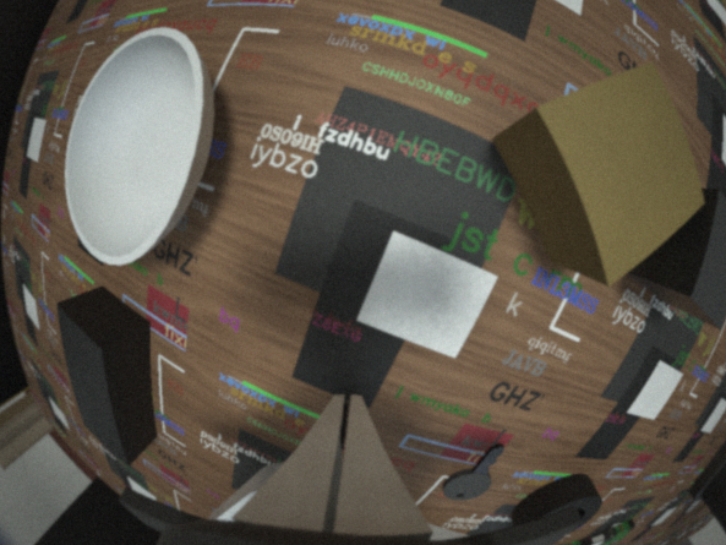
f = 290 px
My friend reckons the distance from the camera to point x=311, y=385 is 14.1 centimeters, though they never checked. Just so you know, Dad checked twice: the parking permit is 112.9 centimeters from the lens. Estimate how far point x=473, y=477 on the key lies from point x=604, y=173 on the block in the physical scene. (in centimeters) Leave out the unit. 13.2
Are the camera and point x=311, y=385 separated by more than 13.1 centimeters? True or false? False
